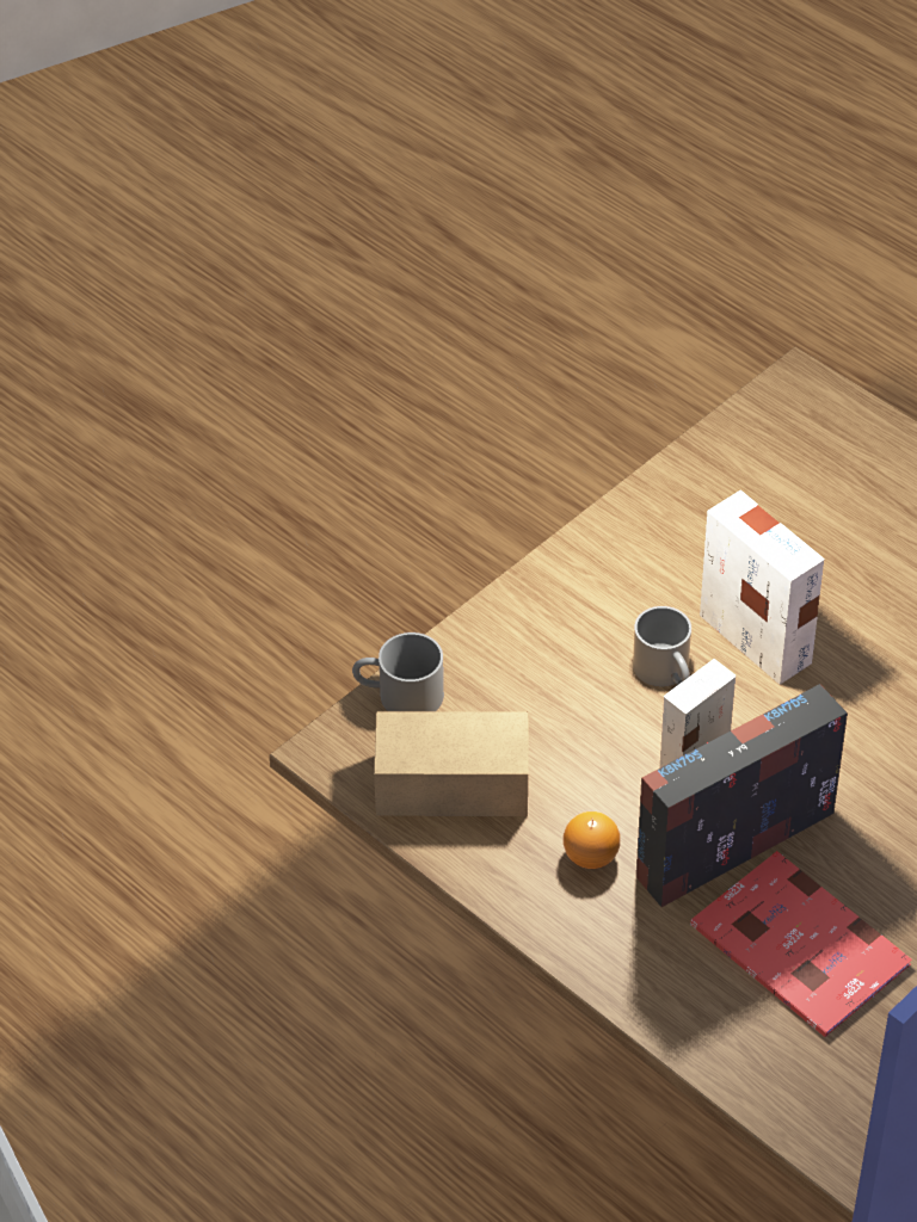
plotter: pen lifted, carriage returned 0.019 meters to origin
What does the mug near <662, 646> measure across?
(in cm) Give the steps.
Depth ≈ 394.4 cm
Opposite edges: (634, 645), (689, 647)
Size in the image = √((689 - 634)² + (647 - 645)²) = 55 px
Focal length ≈ 2970 px
Actual size = depth · size in the image / focal length = 394.4 · 55 / 2970 = 7.3 cm
